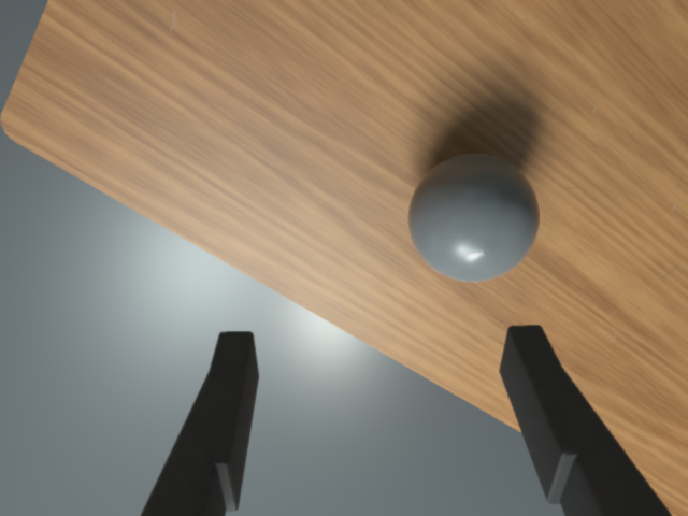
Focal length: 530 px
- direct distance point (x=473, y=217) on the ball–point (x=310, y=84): 3.6 inches.
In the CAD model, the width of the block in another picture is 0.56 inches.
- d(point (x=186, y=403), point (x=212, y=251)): 4.7 inches.
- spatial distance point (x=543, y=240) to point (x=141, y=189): 8.1 inches.
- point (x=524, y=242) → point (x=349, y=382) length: 6.2 inches.
